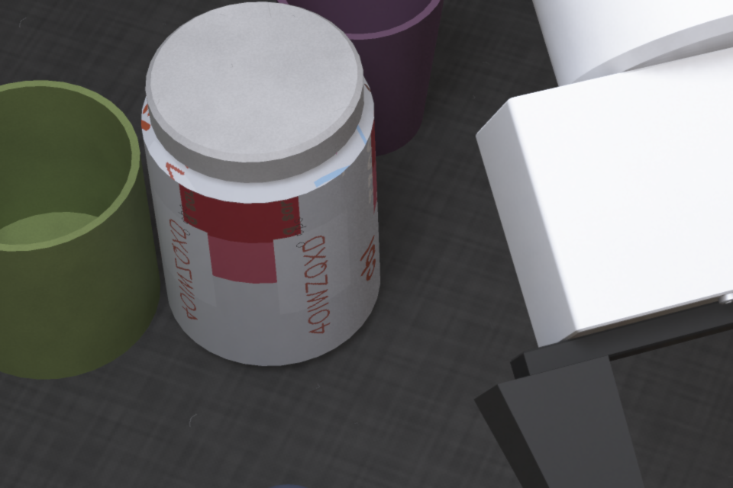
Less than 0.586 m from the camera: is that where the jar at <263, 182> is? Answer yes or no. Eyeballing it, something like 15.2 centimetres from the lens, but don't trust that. no
